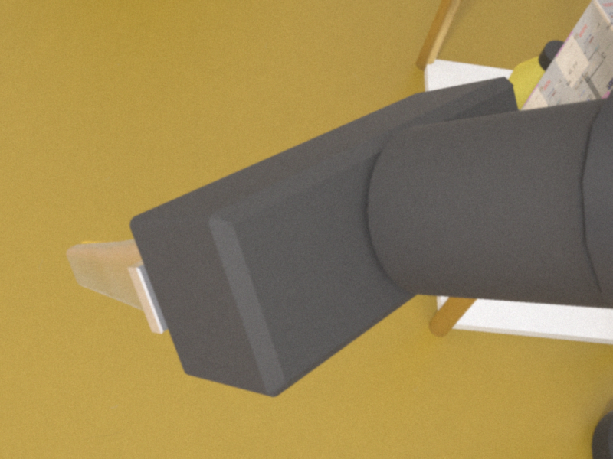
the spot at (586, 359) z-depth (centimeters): 64.4
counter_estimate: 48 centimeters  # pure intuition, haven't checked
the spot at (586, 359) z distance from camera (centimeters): 64.4
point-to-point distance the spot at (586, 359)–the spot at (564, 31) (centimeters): 41
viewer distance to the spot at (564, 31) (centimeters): 85.2
